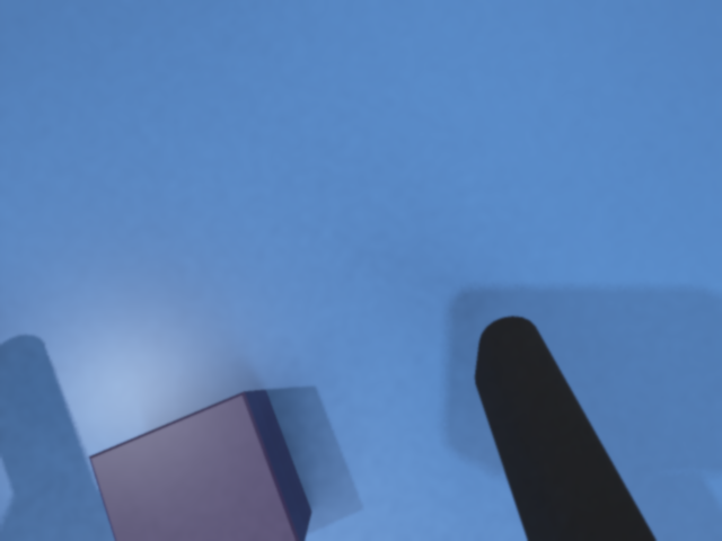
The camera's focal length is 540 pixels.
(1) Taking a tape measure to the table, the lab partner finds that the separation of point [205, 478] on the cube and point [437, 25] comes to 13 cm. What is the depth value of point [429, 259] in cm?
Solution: 13.9 cm from the camera.
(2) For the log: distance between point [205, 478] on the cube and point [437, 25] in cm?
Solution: Straight line: 13 cm.
